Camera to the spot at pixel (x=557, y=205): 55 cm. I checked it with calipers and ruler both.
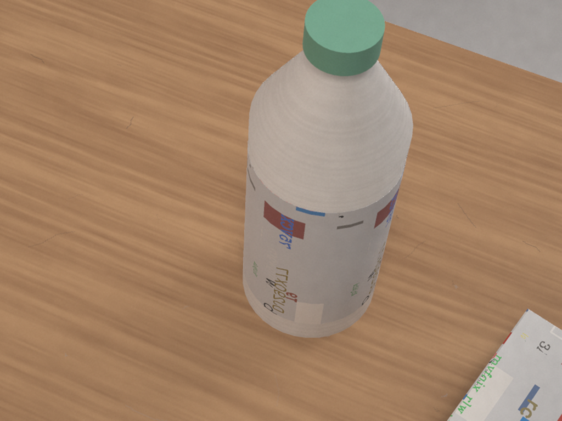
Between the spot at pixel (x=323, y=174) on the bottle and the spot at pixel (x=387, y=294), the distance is 13.5 cm.
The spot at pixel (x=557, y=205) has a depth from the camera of 55 cm.
